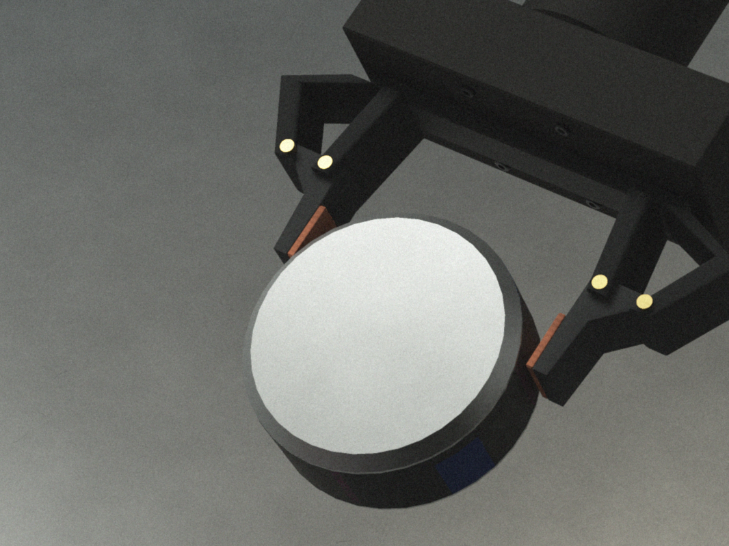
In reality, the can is 83 mm wide.
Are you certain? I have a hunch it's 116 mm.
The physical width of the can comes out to 83 mm.
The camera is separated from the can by 691 mm.
